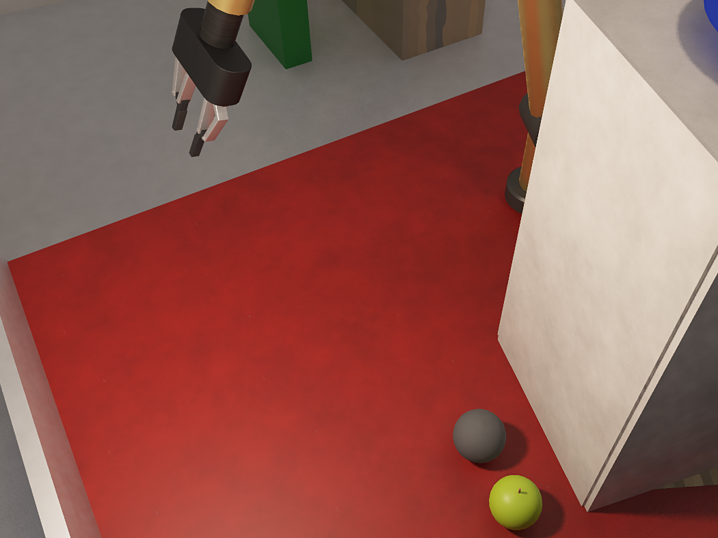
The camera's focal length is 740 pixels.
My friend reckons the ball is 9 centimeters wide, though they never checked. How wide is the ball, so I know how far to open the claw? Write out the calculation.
Distance from the camera ≈ 91.1 cm
Edge pixels: (453, 436), (505, 436)
Apparent span = 505 - 453 = 52 px
True span = distance from the camera * apparent span / focal length = 91.1 * 52 / 740 = 6.4 cm
